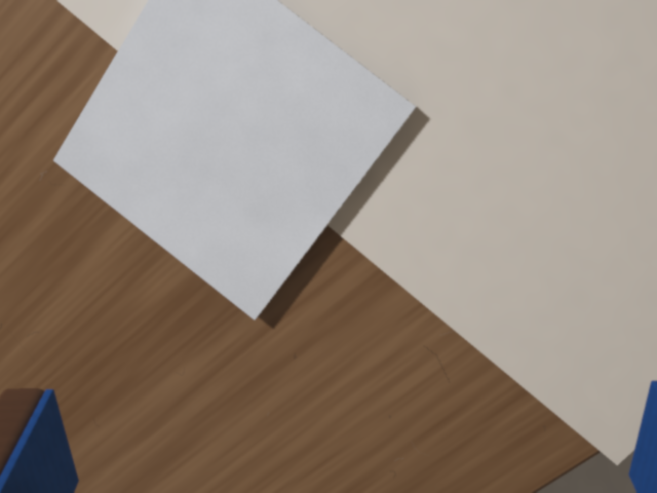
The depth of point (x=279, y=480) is 11.6 inches.
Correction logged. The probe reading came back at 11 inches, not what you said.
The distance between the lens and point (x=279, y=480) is 11 inches.
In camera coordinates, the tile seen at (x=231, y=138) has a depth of 9.8 inches.
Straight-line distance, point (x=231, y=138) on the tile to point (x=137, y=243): 2.2 inches.
